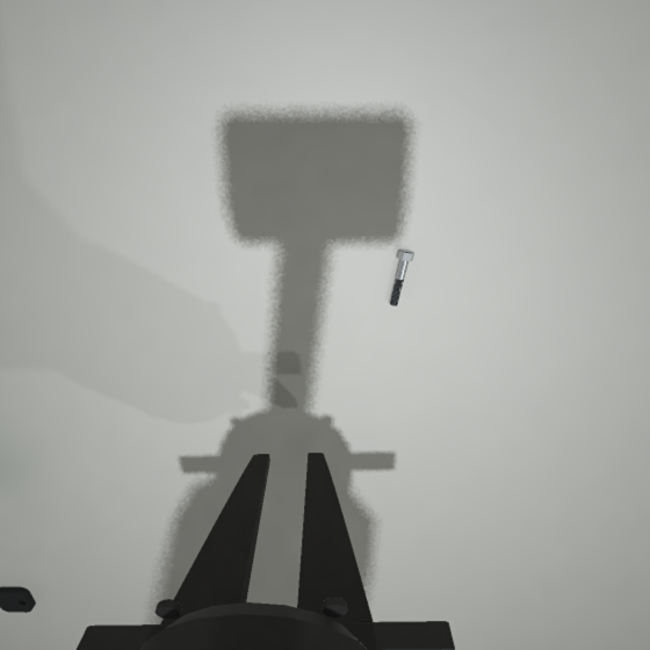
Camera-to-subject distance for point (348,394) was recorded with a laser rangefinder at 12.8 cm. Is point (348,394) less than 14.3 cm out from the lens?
yes
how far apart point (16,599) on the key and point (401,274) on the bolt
23.3 cm
